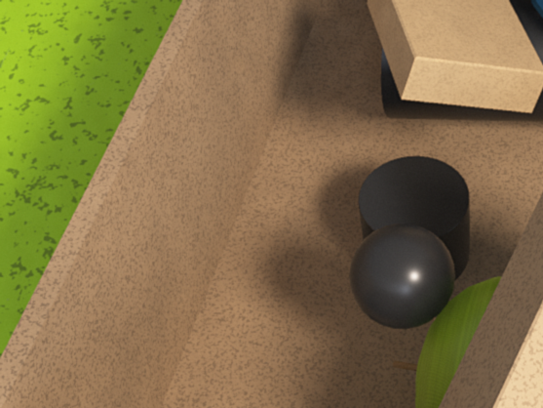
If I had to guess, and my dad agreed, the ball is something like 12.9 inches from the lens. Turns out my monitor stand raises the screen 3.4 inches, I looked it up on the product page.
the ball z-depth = 15.5 inches
